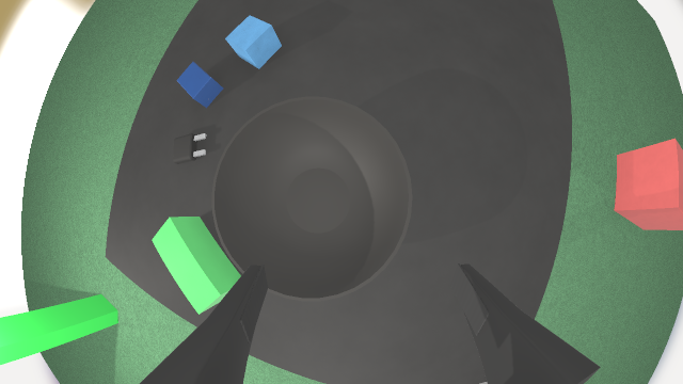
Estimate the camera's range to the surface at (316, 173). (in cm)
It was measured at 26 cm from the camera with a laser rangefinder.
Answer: 26 cm
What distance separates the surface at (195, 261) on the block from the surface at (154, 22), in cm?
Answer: 213.3 cm
